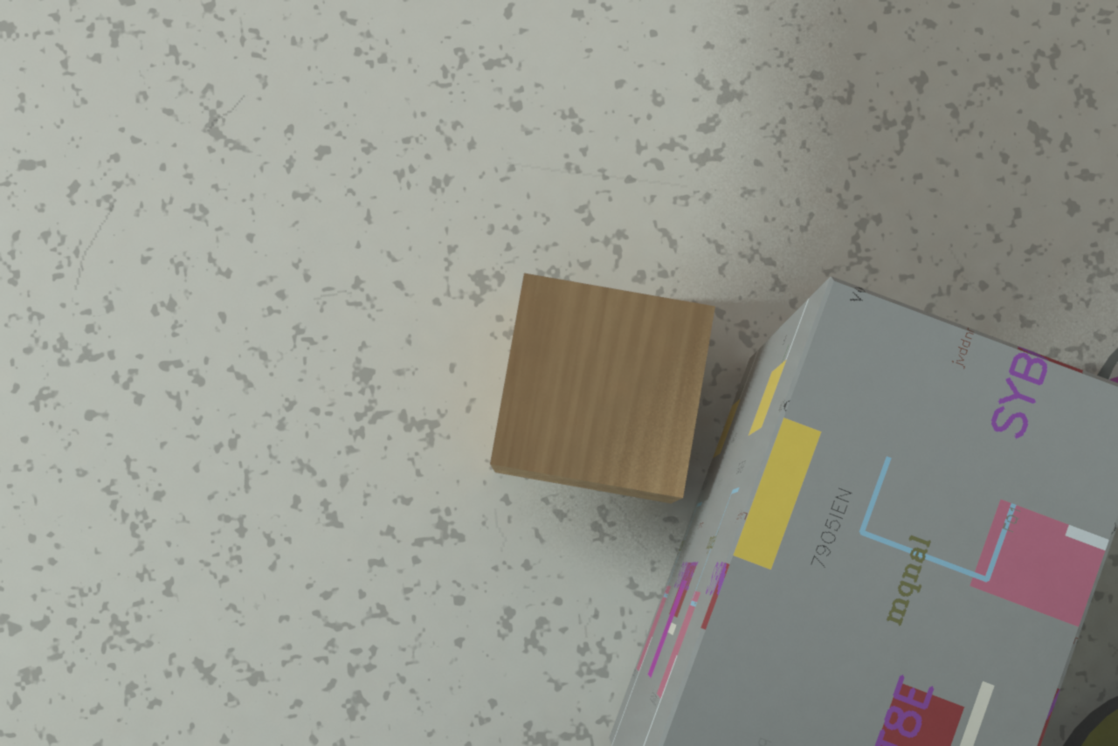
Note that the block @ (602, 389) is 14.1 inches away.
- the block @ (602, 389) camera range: 14.1 inches.
